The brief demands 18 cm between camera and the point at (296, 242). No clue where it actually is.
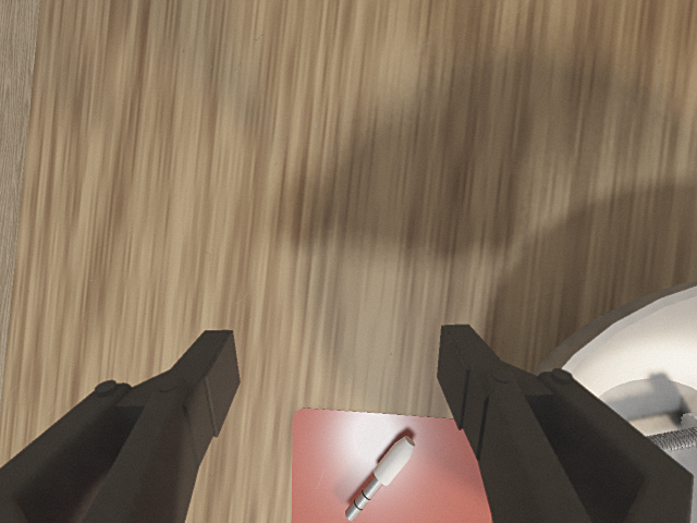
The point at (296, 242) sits 20.2 cm from the camera.
